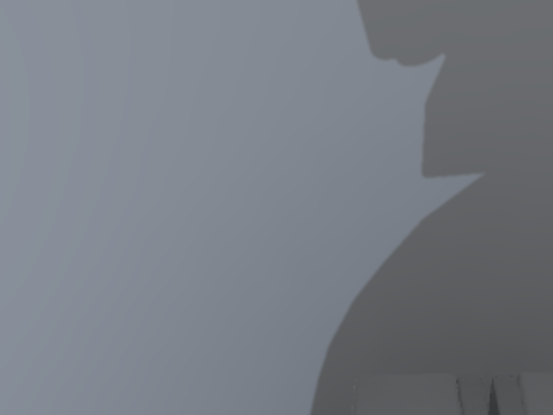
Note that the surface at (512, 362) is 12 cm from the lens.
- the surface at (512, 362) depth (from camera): 12 cm
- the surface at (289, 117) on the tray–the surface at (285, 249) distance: 1.4 cm
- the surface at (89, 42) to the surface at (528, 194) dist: 4.1 cm
